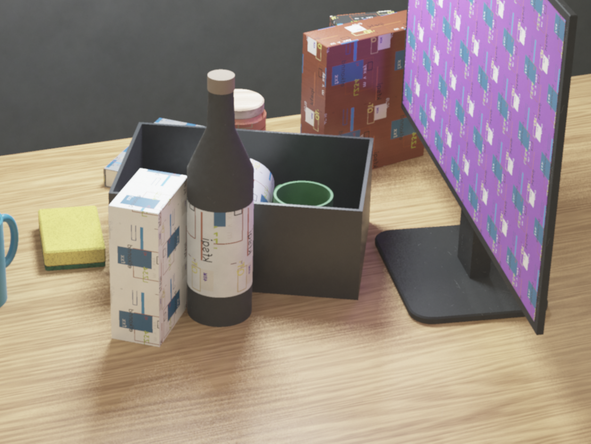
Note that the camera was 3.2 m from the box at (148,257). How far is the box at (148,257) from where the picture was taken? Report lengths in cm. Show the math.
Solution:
Depth ≈ 320.0 cm (given)
Answer: 320.0 cm
